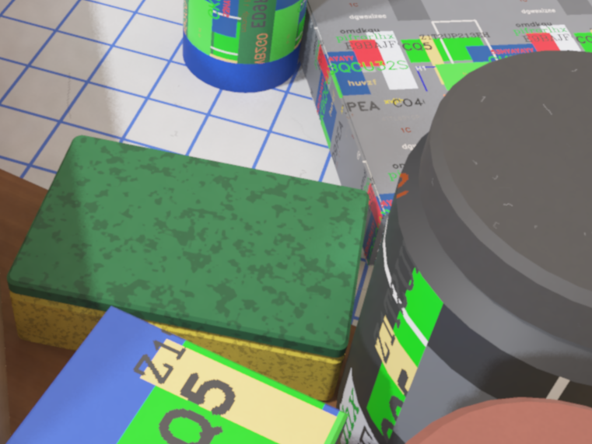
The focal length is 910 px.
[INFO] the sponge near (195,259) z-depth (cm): 27.1
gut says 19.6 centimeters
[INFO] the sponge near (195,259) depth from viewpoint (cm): 27.1
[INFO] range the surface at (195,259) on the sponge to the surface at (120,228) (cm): 2.6
